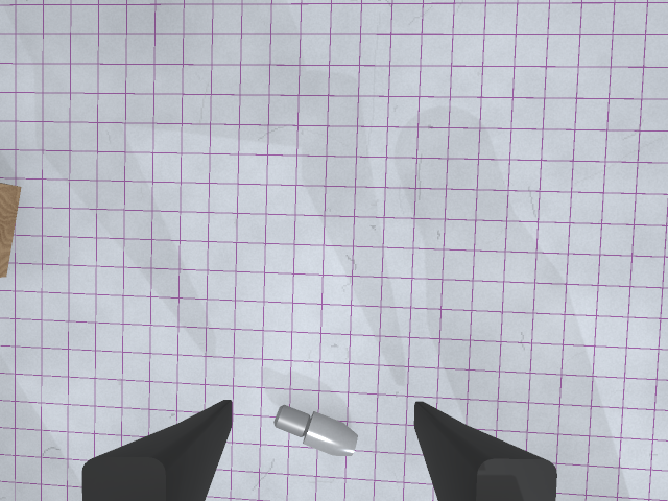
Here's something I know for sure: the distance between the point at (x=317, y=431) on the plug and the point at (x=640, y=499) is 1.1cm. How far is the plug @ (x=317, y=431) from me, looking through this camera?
14.1cm

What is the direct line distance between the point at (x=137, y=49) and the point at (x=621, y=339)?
23.5cm

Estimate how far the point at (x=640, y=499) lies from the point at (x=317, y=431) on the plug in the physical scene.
Roughly 13.6cm. The 1.1cm figure must have the wrong number or unit.

